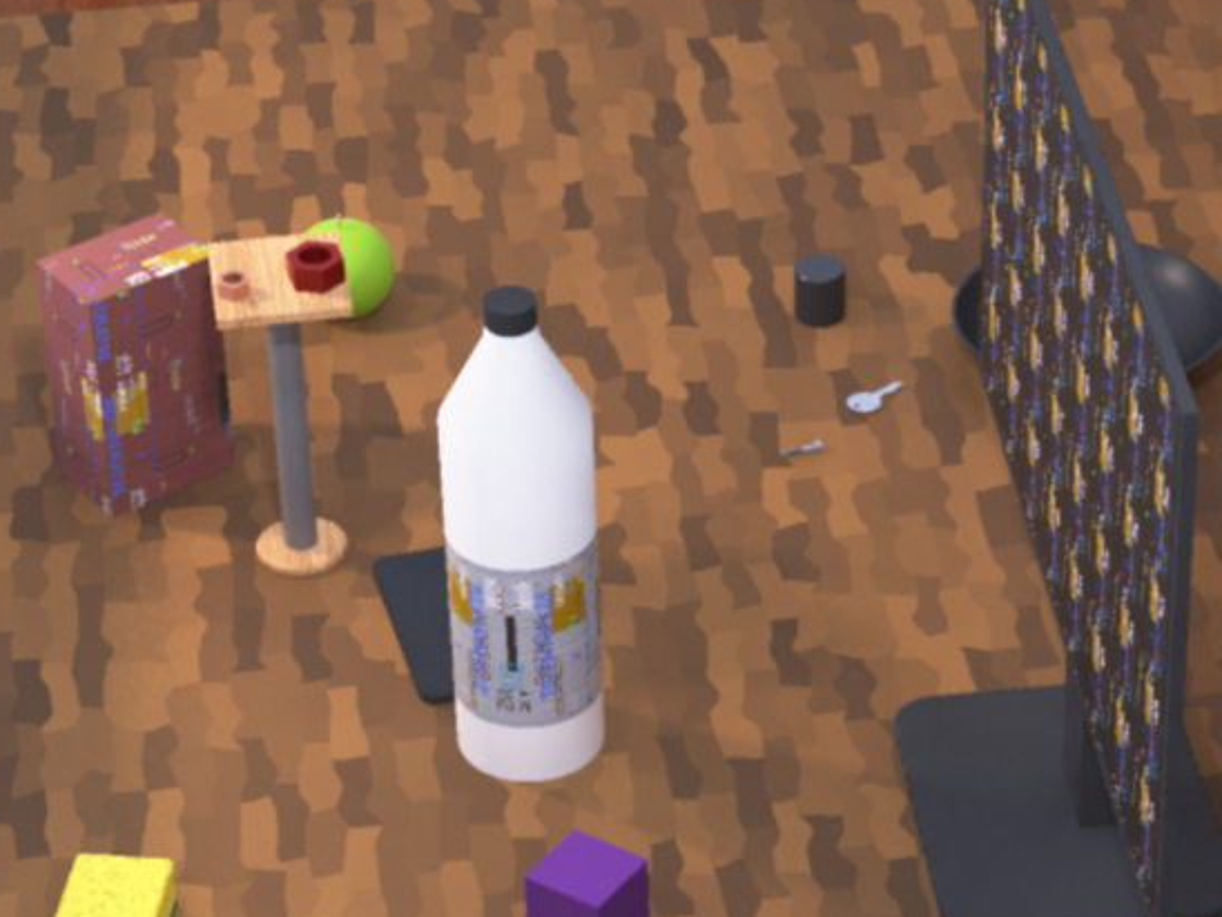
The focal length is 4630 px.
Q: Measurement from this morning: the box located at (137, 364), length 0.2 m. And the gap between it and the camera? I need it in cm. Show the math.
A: Real size = 20.0 cm (your figure)
Edge pixels: (121, 228), (153, 501)
Size in pixels = √((153 − 121)² + (501 − 228)²) = 275 px
Distance = focal length × real size / size in pixels = 4630 × 20.0 / 275 = 336.7 cm
